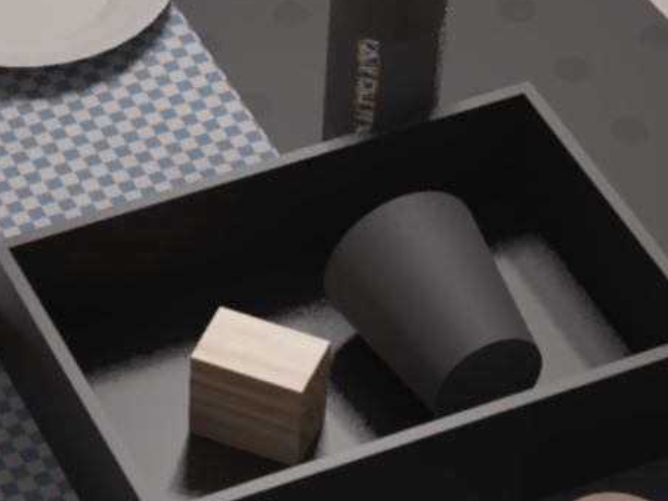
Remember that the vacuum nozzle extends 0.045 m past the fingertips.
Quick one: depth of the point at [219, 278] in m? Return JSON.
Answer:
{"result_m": 1.8}
